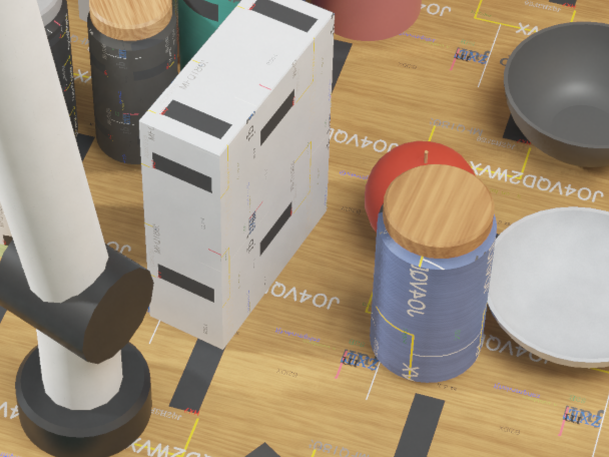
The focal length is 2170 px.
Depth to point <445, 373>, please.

Approximately 1.45 metres.

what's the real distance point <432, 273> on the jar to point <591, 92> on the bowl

It comes to 0.33 metres.

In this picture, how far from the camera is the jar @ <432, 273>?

About 1.37 metres from the camera.

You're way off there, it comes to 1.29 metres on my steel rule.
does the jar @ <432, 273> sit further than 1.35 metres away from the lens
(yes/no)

No

